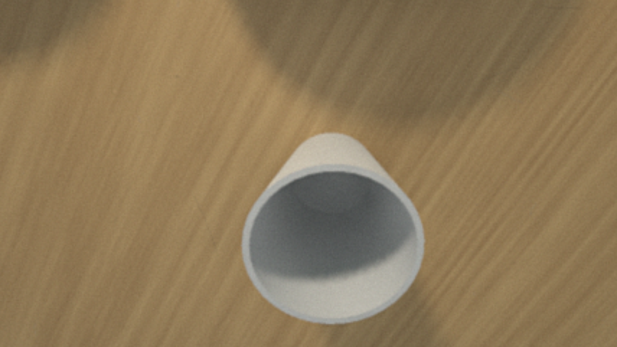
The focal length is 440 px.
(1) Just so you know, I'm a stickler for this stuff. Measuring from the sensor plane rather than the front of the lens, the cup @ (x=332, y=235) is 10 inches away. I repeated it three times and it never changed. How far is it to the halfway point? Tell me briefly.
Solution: Going by the figure you gave, it's 5 inches.
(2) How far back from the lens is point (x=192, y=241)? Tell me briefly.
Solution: Relative to the camera, point (x=192, y=241) sits at a depth of 11.4 inches.
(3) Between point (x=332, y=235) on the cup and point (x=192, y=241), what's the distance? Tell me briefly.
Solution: Measured in 3D, the distance from point (x=332, y=235) on the cup to point (x=192, y=241) is 3.8 inches.
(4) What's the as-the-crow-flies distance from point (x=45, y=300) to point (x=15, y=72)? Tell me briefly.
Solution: The segment joining point (x=45, y=300) and point (x=15, y=72) has a length of 5.9 inches.
